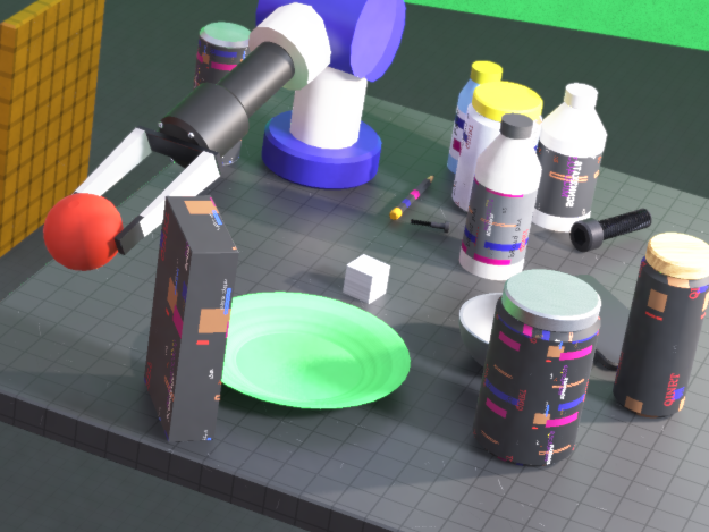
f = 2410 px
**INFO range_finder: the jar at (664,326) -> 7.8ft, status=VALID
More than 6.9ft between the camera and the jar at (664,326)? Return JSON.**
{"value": true}

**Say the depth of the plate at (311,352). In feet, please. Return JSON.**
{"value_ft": 8}

